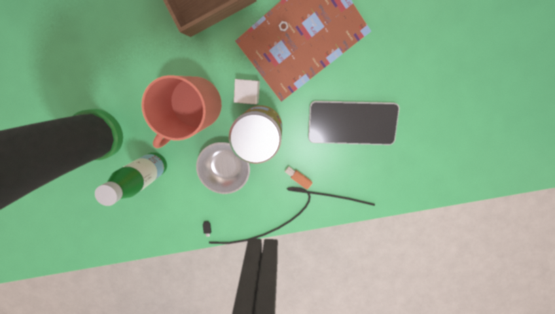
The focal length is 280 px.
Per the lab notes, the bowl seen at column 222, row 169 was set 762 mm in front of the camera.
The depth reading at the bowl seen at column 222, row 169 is 762 mm.
